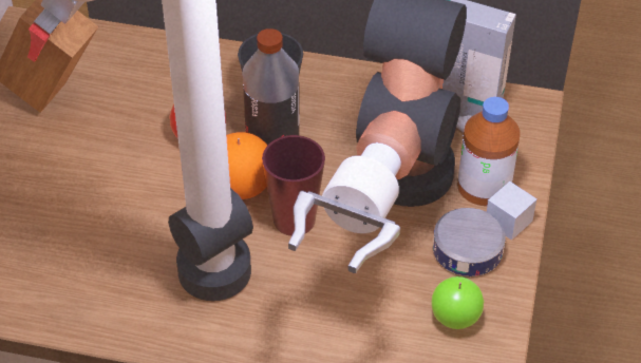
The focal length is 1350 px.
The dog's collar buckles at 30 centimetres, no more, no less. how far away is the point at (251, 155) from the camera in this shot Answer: 164 centimetres
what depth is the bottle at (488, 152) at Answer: 161 centimetres
